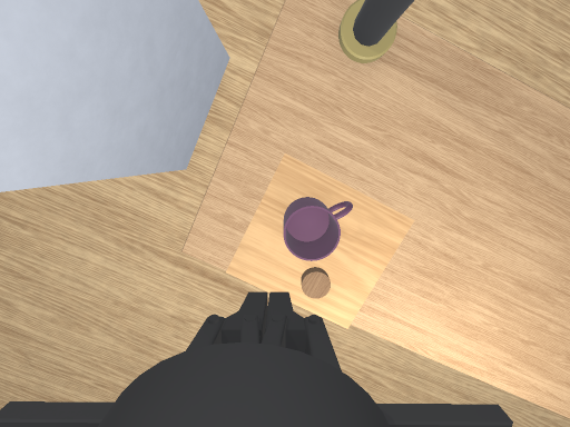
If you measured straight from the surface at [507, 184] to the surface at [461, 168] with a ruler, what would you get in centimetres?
9.2
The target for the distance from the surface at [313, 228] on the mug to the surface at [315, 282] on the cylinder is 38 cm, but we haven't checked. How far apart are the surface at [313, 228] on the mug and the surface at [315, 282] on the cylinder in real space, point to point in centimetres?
10.3
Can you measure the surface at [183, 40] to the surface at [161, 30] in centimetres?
12.5
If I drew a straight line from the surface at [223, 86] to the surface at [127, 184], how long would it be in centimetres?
67.1
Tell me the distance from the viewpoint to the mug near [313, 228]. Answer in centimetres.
51.5
